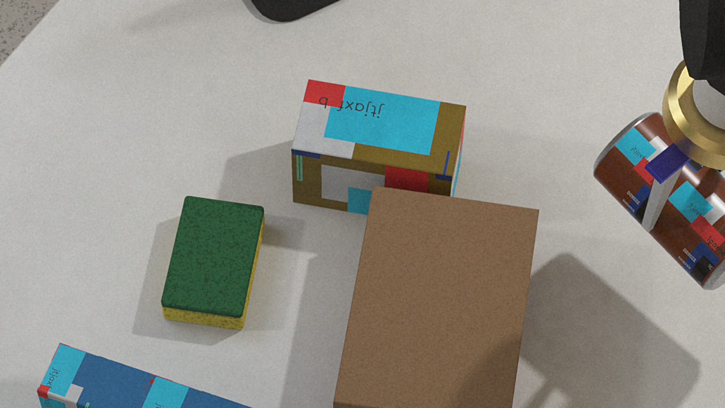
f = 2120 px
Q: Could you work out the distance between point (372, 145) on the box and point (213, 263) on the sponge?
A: 0.5 feet.
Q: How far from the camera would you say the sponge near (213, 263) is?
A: 5.2 feet.
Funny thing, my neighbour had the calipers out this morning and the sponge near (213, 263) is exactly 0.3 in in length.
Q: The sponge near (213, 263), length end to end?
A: That 0.3 in doesn't fit this picture. I'd estimate 0.3 feet.
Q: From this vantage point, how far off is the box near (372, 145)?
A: 5.2 feet.
